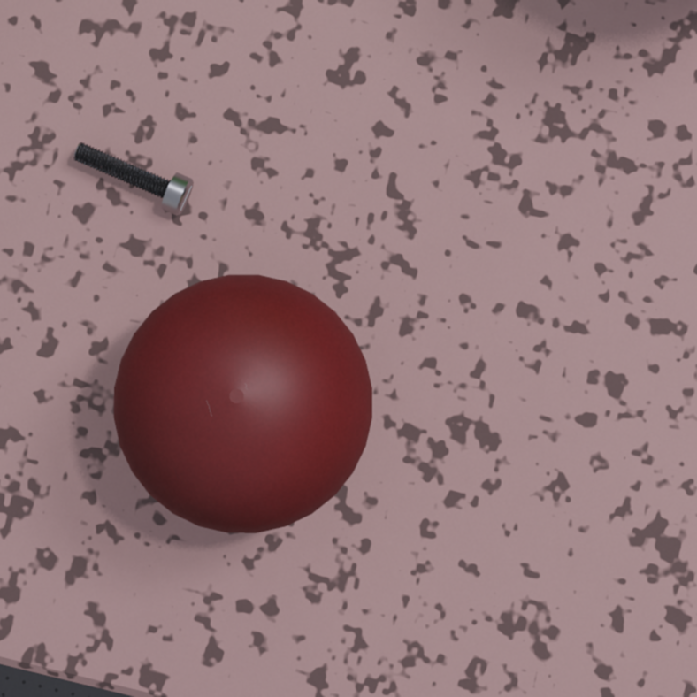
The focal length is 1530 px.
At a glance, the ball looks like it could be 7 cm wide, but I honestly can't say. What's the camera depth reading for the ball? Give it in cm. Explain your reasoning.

True size ≈ 5.4 cm
Opposite edges: (114, 403), (371, 403)
Apparent size = 371 - 114 = 257 px
Depth = focal length · true size / apparent size = 1530 · 5.4 / 257 = 32.1 cm
